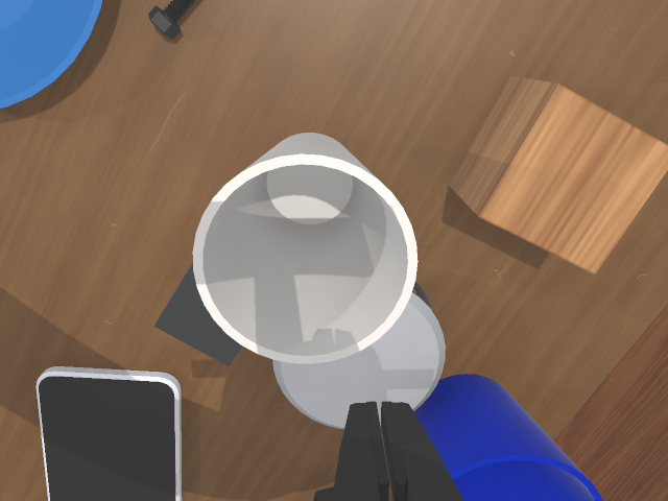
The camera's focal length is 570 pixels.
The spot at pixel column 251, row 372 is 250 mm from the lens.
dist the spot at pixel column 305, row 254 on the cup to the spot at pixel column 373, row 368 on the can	54 mm.
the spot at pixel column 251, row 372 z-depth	250 mm.
